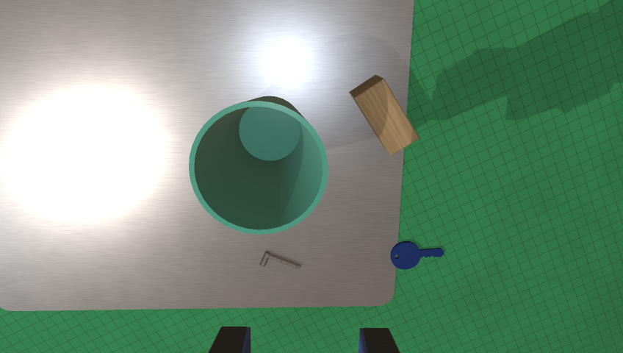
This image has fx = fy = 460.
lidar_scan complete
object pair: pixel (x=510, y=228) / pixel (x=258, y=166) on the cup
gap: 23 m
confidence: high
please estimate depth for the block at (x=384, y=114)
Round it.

About 33 cm.

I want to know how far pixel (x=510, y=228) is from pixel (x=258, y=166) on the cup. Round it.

About 23 cm, going by the photo. Is 23 m a typo?

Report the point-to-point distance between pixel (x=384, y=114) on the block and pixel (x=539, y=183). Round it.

About 16 cm.

